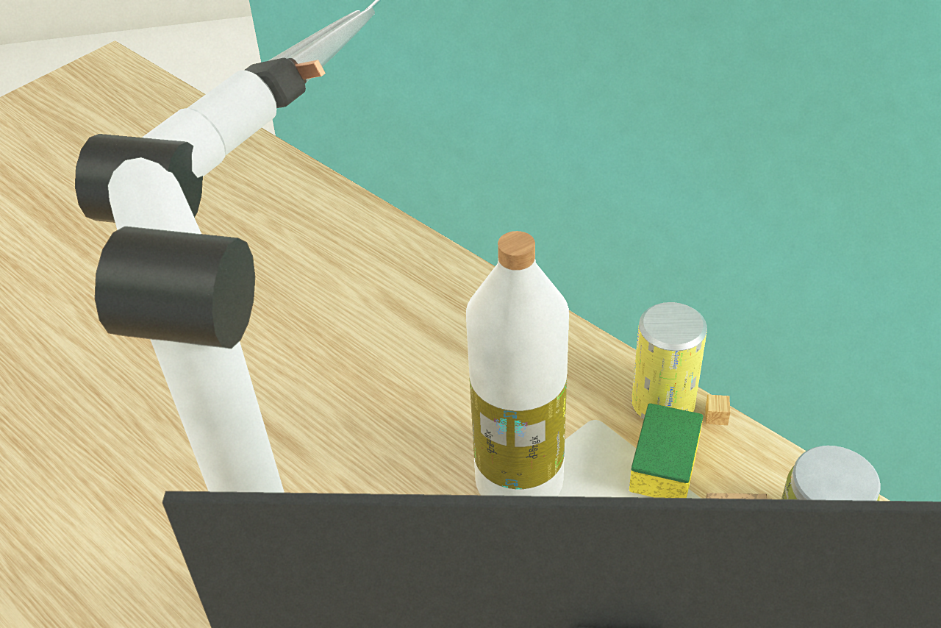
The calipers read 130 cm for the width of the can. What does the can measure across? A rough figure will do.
About 6 cm, going by the photo. Is 130 cm a typo?
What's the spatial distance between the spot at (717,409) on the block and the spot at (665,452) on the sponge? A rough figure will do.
9 cm.
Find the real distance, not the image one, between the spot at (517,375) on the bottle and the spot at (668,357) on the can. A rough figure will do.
20 cm.
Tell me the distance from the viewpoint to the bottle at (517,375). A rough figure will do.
95 cm.
